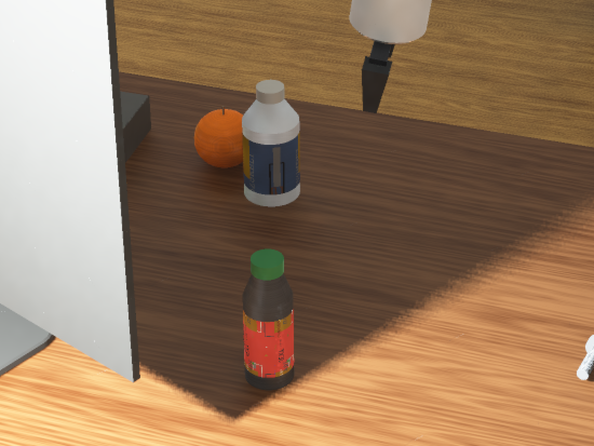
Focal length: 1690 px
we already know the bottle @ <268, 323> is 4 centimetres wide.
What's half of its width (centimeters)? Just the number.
2

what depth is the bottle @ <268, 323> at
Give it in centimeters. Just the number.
136

